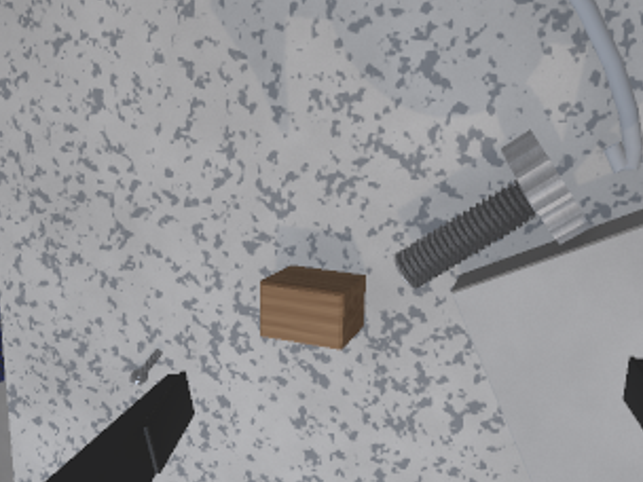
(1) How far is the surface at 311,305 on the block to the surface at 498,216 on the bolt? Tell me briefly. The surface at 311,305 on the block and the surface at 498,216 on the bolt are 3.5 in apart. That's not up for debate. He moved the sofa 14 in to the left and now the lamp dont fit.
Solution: 3.5 in
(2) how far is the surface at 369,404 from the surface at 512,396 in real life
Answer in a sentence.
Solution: It comes to 3.3 in.
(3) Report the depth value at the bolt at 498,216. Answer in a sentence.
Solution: That's 7.1 in.
